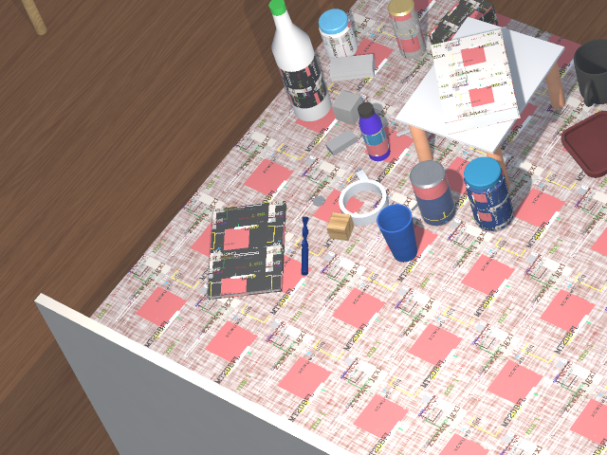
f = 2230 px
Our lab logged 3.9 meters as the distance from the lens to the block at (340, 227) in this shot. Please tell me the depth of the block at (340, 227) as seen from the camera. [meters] 3.9 meters
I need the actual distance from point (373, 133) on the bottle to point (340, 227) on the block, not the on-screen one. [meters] 0.19 meters
